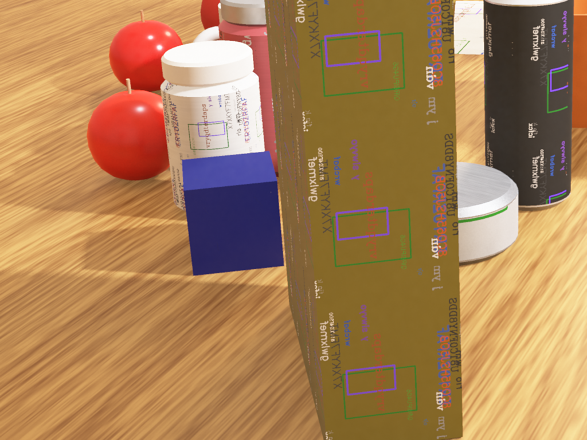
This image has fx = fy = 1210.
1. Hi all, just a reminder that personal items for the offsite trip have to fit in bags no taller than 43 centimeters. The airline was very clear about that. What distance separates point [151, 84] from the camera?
103.5 centimeters
